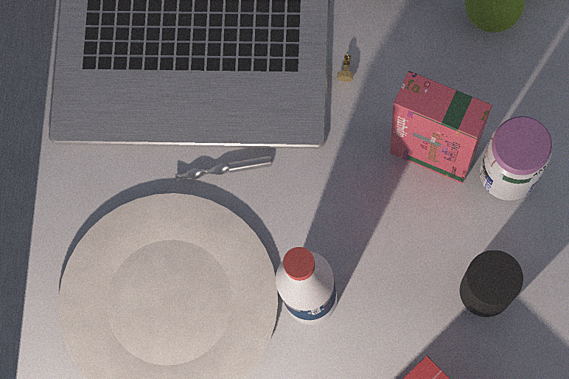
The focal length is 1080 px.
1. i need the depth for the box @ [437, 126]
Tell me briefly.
43.9 in, roughly.
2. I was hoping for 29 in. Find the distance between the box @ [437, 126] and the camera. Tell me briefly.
43.9 in.
